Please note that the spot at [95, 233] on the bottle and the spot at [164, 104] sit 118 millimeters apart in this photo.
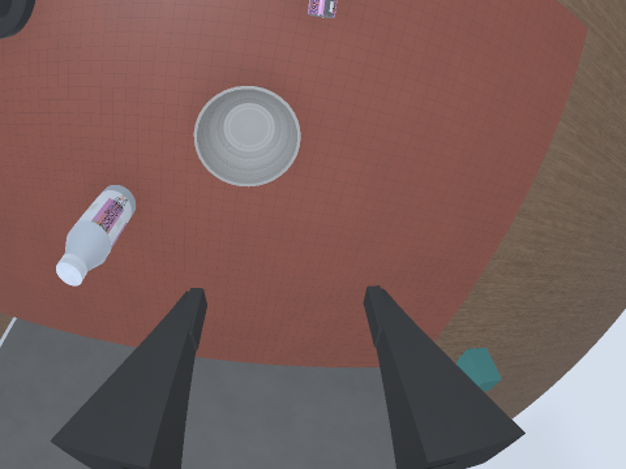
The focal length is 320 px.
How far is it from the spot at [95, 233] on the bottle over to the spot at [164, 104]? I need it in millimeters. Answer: 118
